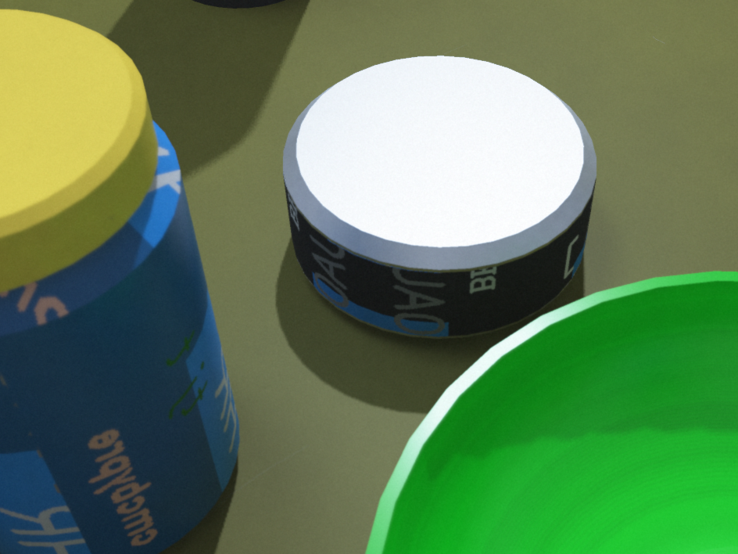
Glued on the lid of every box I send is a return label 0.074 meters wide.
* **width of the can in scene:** 0.08 meters
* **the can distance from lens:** 0.274 meters
